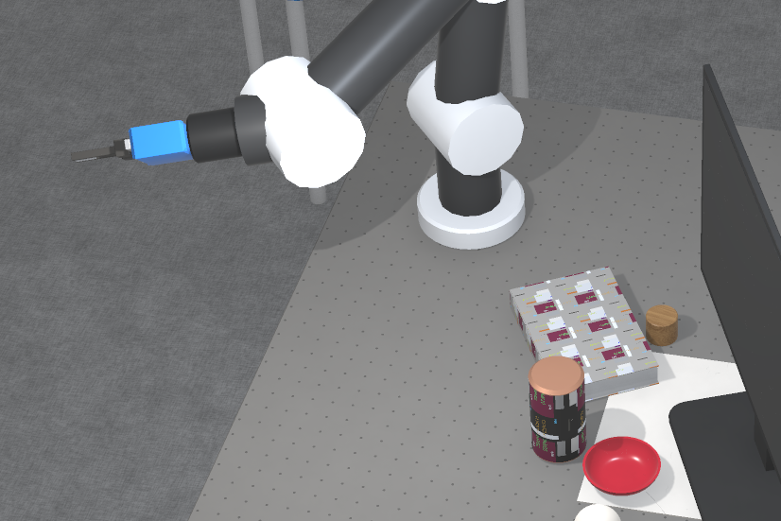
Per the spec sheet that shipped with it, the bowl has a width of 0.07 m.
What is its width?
0.07 m
